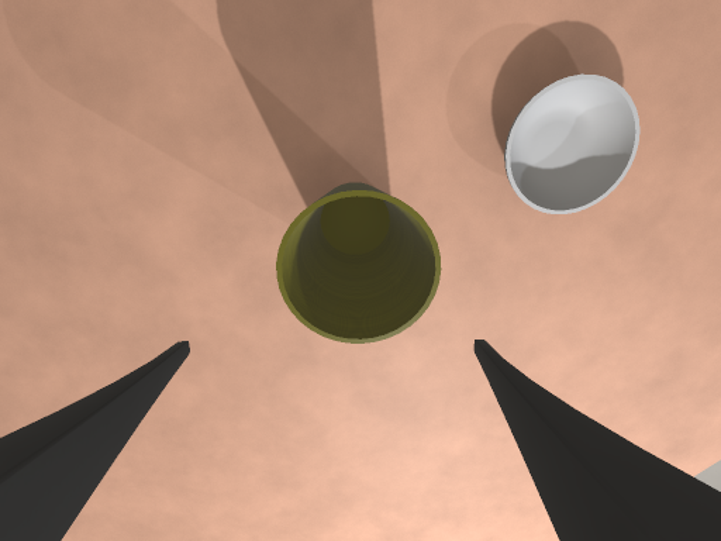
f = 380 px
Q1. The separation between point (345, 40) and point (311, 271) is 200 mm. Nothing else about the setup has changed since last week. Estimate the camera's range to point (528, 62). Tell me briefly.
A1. 335 mm.

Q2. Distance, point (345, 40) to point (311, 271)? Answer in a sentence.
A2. It's 200 mm, as stated.

